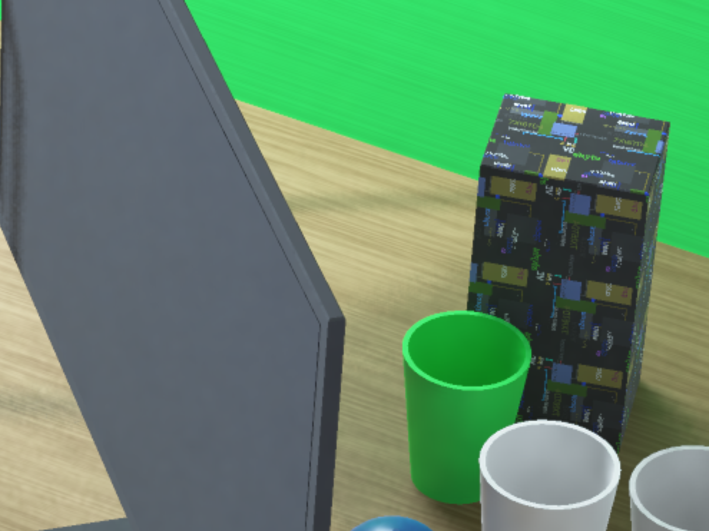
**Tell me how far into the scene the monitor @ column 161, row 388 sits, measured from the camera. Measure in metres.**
2.57 m

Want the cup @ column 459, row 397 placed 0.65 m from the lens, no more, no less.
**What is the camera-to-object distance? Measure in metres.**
2.79 m

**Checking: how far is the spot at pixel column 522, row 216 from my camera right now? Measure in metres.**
2.81 m

